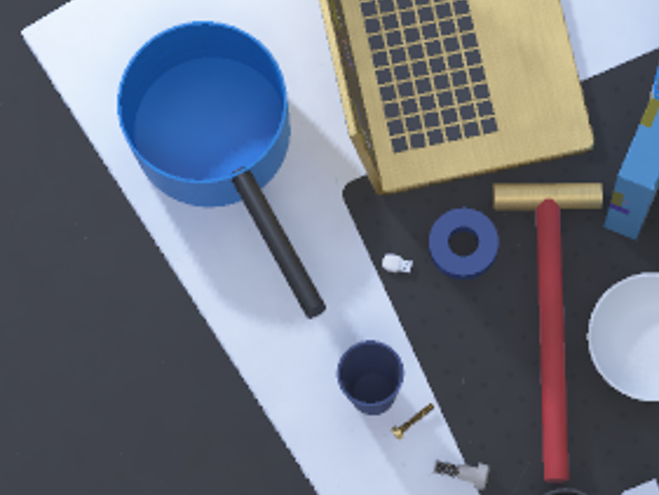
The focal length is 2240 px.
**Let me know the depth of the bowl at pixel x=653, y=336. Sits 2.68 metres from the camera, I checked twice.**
2.68 metres

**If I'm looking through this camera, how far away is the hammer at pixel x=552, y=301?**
approximately 2.67 metres

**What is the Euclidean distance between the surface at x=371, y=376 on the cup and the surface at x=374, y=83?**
approximately 0.37 metres

